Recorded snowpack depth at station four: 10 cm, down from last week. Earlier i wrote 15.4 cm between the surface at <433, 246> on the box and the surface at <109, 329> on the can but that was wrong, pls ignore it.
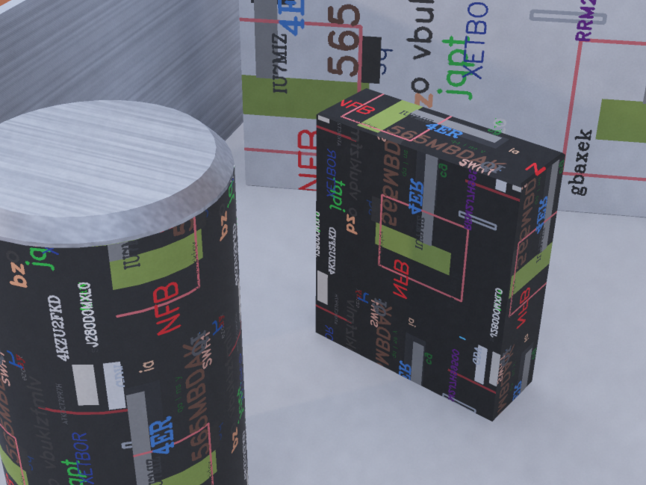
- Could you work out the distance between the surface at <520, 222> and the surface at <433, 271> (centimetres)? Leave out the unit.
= 3.9
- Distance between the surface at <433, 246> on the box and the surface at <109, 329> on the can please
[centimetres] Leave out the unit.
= 12.9
